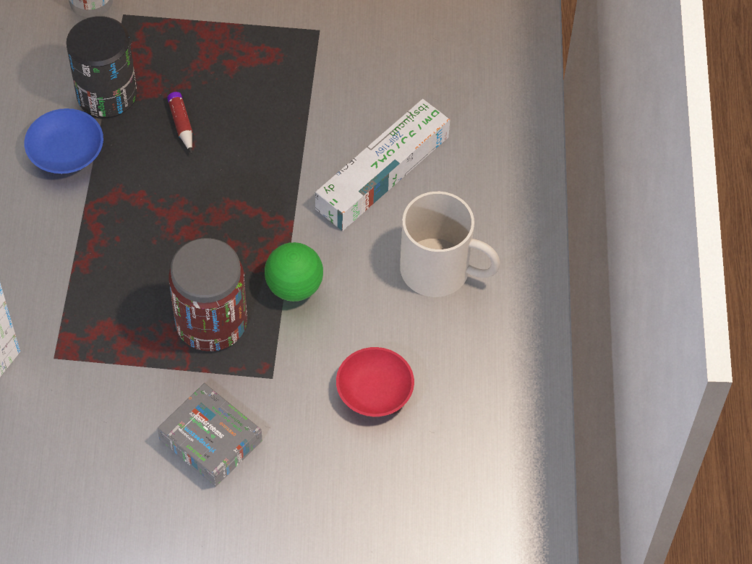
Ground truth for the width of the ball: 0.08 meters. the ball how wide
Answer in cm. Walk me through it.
True size ≈ 8.0 cm (your figure)
So the width is 8.0 cm.
